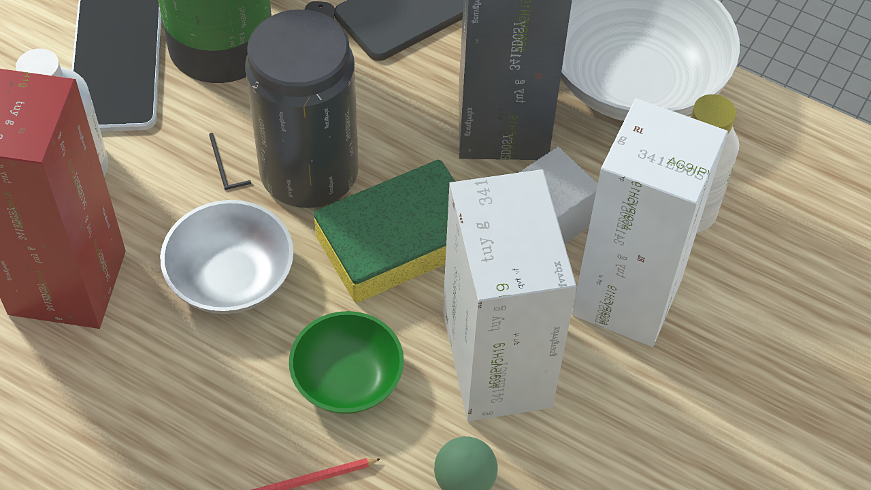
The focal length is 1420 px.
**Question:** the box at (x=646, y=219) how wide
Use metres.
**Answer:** 0.071 m

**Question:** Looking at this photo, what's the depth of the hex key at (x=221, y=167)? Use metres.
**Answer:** 1.111 m

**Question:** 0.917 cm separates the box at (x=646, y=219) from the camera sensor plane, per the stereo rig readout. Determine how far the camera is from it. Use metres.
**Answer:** About 0.917 m, going by the photo. Is 0.917 cm a typo?

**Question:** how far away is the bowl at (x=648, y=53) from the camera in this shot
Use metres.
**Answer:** 1.185 m

